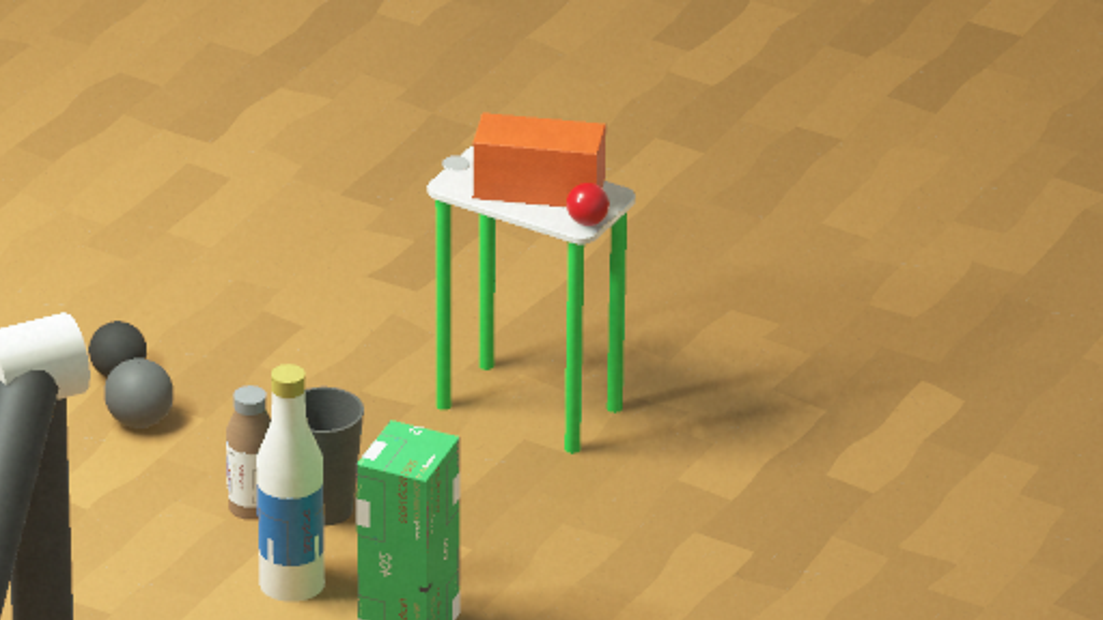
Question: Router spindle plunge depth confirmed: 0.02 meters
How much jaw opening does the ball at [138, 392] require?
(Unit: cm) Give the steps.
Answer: Distance ≈ 506.1 cm
Edges: (104, 393), (173, 393)
Size in the image = 173 - 104 = 69 px
Focal length ≈ 5320 px
Actual size = distance × size in the image / focal length = 506.1 × 69 / 5320 = 6.6 cm
